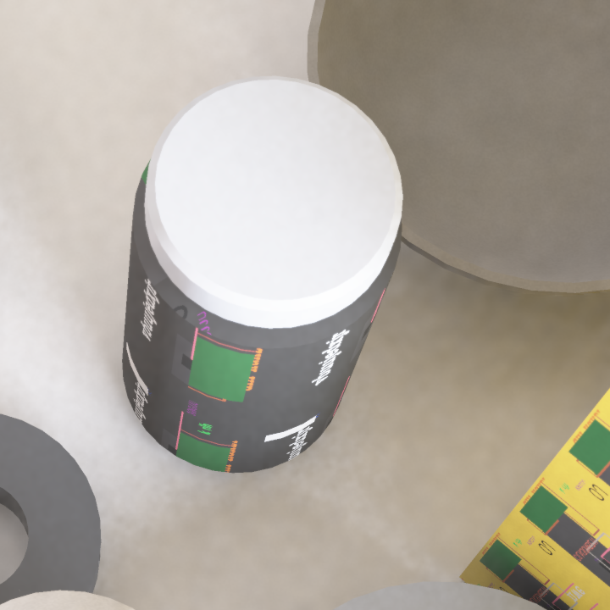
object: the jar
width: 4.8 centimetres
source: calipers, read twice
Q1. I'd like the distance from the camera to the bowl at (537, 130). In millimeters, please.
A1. 471 millimeters.

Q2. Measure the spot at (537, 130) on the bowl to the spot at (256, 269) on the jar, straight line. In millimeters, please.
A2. 145 millimeters.

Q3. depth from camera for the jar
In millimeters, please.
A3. 349 millimeters.

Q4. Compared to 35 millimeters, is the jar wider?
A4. Yep.

